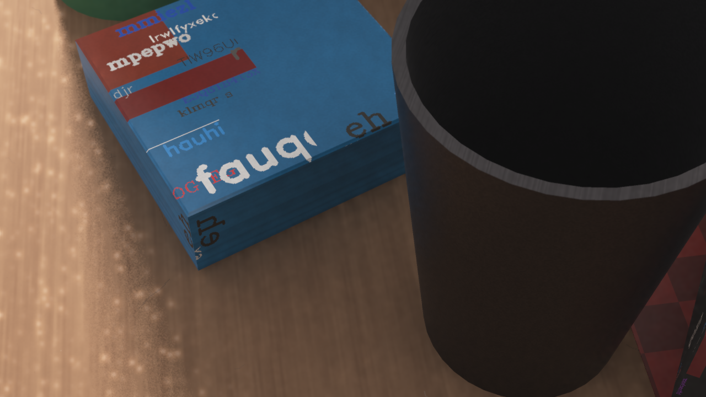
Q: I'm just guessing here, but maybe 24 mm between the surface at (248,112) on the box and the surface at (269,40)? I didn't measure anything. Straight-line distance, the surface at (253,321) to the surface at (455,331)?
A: 61 mm
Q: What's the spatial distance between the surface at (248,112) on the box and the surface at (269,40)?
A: 31 mm
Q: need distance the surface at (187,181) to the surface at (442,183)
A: 99 mm
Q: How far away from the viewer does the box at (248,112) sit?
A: 307 mm
